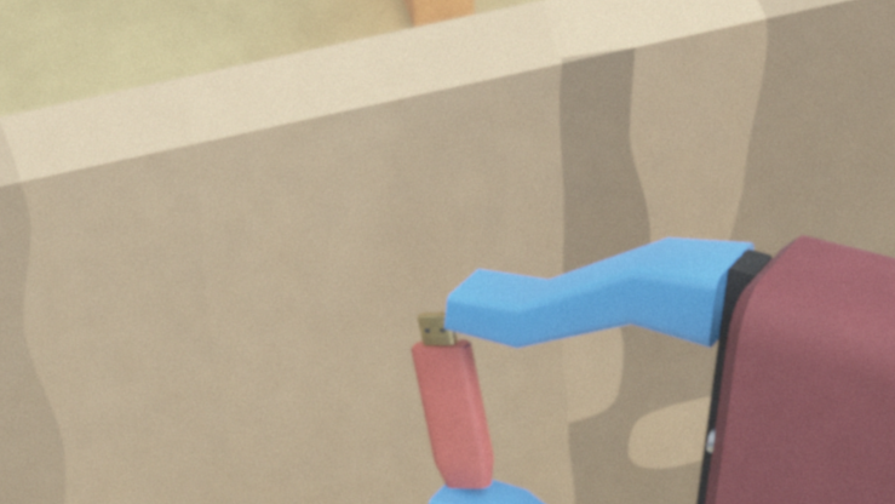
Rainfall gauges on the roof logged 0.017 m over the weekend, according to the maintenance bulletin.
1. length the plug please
roughly 0.04 m
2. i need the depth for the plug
roughly 0.655 m
